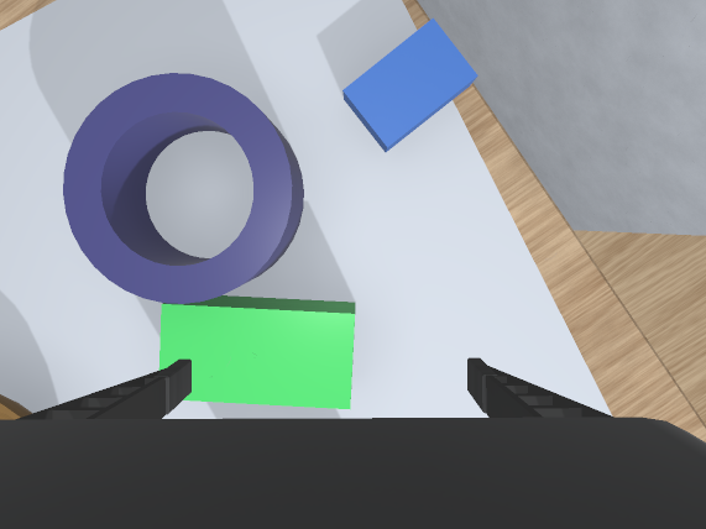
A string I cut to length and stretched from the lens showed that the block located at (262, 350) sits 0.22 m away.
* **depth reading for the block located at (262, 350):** 0.22 m
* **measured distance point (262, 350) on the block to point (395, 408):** 0.081 m
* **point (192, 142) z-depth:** 0.242 m
